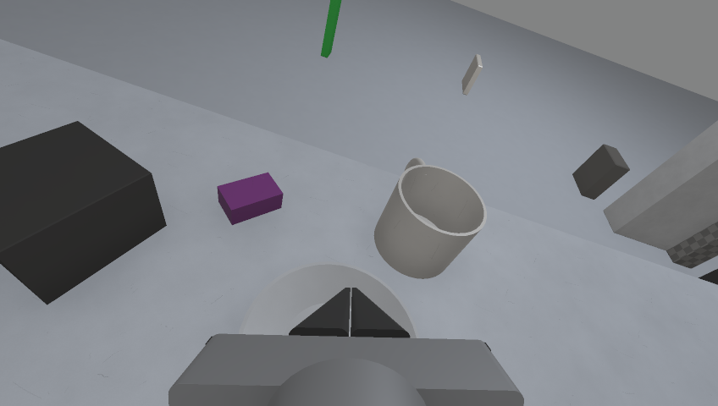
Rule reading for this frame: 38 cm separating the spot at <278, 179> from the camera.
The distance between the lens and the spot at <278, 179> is 38 cm.
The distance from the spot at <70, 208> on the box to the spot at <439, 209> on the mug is 33.2 cm.
